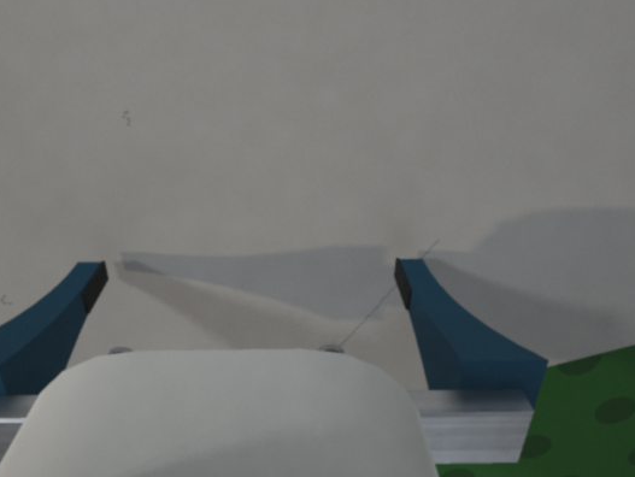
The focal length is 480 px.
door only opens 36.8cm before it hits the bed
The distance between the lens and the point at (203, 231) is 13.7cm.
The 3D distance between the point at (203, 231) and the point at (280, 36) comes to 5.8cm.
